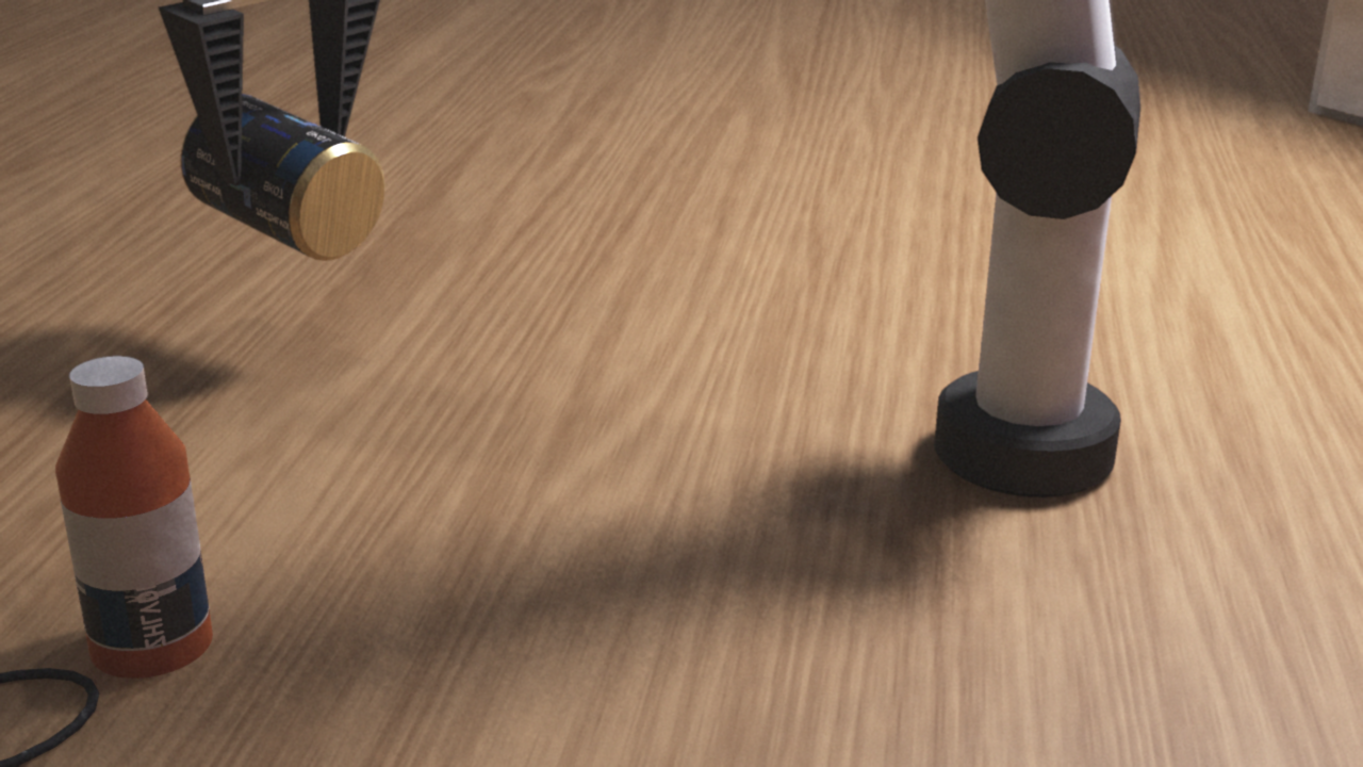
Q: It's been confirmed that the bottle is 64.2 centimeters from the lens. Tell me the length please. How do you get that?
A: Depth ≈ 64.2 cm, as given
Opposite edges: (104, 357), (153, 676)
Size in pixels = √((153 − 104)² + (676 − 357)²) = 323 px
Focal length ≈ 1580 px
Real size = depth × size in pixels ÷ focal length = 64.2 × 323 ÷ 1580 = 13.1 cm
